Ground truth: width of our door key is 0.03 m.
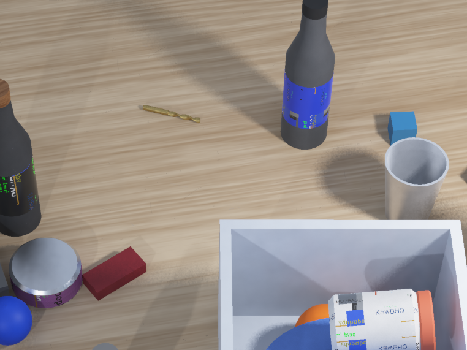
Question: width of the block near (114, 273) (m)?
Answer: 0.04 m

